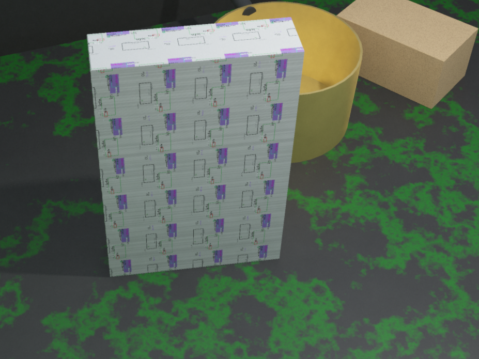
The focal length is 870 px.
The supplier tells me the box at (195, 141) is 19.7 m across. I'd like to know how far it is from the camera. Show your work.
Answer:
19.7 m can't be right, so I'll go by the picture.
Actual size ≈ 19.7 cm
Opposite edges: (98, 155), (293, 137)
Apparent size = √((293 - 98)² + (155 - 137)²) = 196 px
Distance = focal length × actual size / apparent size = 870 × 19.7 / 196 = 87.4 cm
